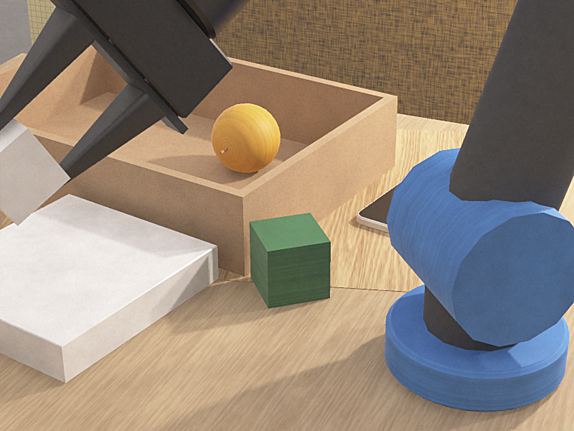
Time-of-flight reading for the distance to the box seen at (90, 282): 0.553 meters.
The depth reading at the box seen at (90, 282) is 0.553 meters.
